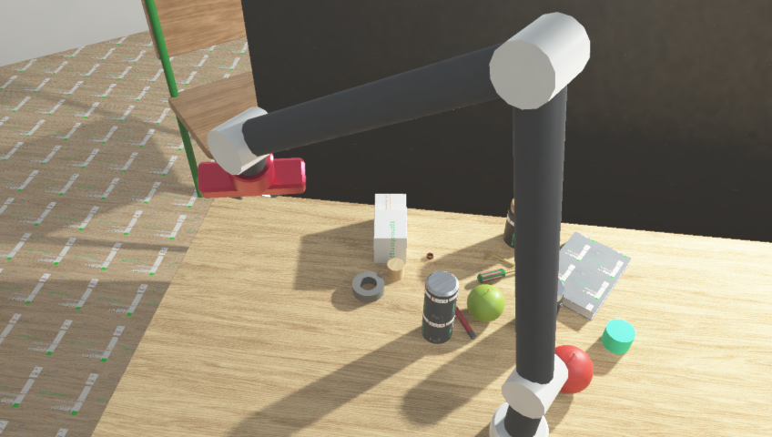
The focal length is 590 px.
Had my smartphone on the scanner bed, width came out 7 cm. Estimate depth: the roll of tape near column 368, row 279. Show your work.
Real span ≈ 5.6 cm
Edge pixels: (352, 287), (383, 287)
Span in pixels = 383 - 352 = 31 px
Distance = focal length * real span / span in pixels = 590 * 5.6 / 31 = 106.6 cm
